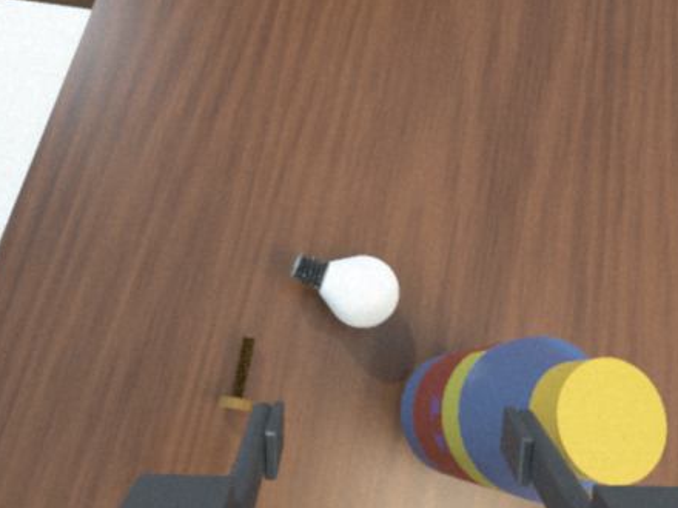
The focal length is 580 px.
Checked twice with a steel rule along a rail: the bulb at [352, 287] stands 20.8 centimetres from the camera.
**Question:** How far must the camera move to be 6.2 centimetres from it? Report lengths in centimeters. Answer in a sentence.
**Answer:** That would be 14.6 centimetres.

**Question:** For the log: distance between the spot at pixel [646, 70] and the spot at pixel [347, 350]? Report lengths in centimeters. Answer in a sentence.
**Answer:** I get 21.1 centimetres.

